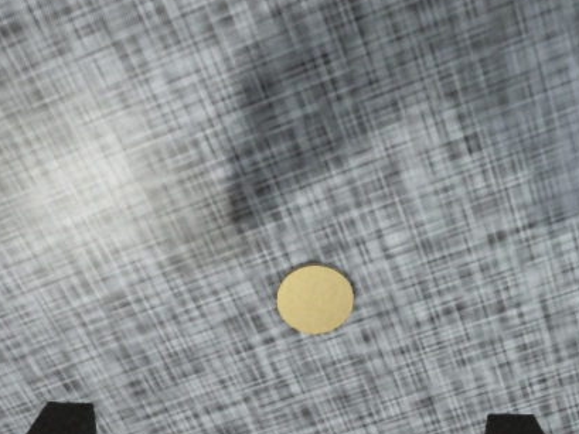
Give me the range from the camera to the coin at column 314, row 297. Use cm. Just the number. 20.1
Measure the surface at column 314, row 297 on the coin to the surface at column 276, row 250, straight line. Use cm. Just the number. 1.9
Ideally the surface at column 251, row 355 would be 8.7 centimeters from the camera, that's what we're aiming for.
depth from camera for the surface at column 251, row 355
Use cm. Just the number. 21.1
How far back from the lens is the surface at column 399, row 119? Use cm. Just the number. 18.2
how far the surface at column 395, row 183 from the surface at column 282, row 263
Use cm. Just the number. 4.2
